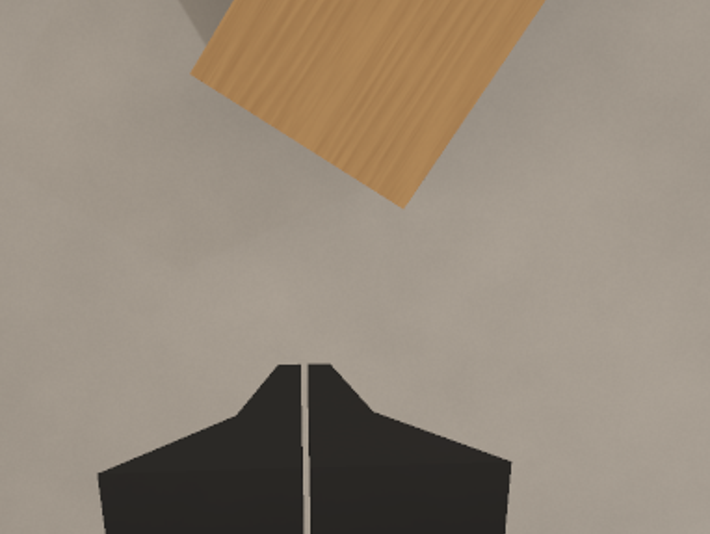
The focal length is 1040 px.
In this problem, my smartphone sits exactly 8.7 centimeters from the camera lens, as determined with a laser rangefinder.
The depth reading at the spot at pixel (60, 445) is 28 centimeters.
